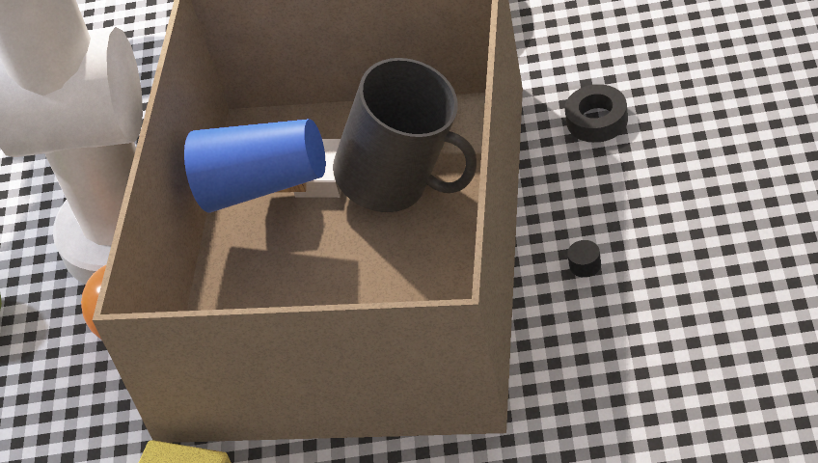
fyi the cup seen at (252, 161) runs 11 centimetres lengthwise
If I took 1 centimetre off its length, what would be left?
10 centimetres
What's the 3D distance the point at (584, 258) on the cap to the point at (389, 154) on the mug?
17 centimetres
